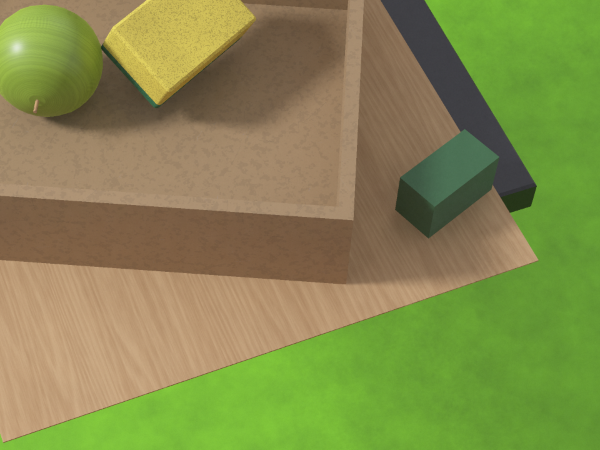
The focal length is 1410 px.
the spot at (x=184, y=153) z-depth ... 1.005 m.
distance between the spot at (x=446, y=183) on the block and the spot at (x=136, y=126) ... 0.231 m.
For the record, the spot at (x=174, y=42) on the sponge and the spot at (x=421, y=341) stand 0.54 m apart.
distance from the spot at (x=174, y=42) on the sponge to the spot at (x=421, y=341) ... 0.54 m.
